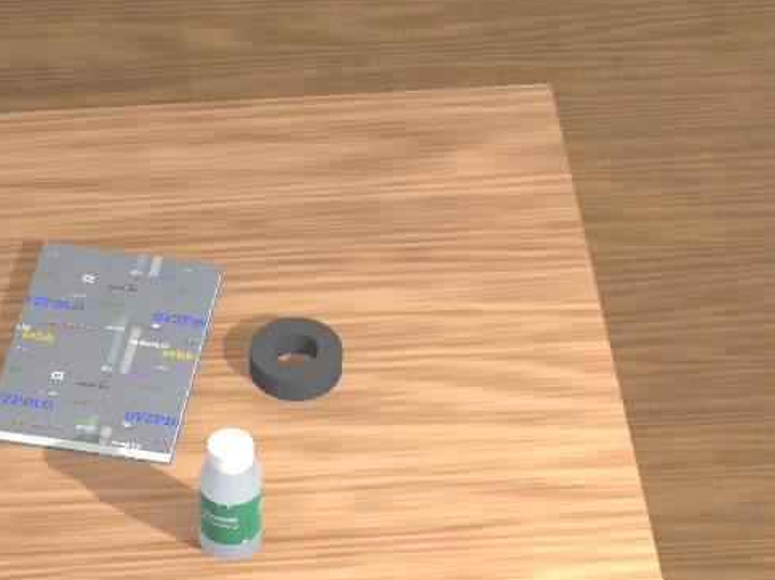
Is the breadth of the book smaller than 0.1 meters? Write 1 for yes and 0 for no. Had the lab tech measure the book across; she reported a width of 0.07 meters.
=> 1.
